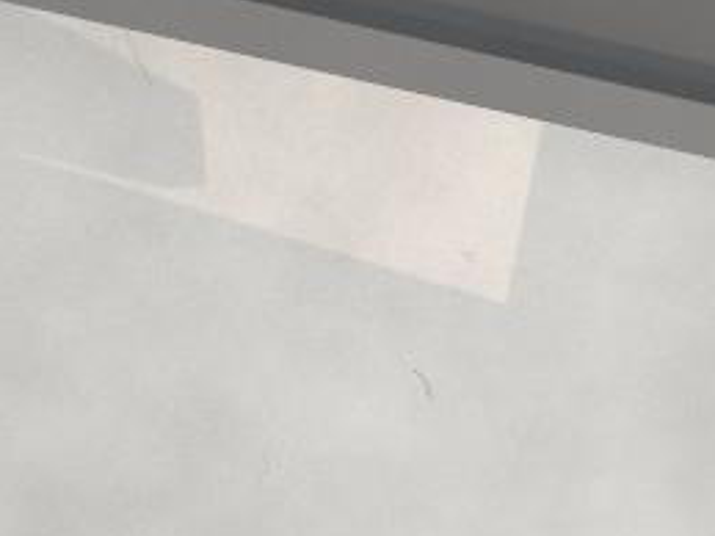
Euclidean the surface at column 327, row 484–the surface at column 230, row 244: 50 mm
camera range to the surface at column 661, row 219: 172 mm
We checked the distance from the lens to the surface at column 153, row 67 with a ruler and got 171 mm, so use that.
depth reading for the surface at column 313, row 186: 177 mm
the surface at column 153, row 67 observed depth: 171 mm
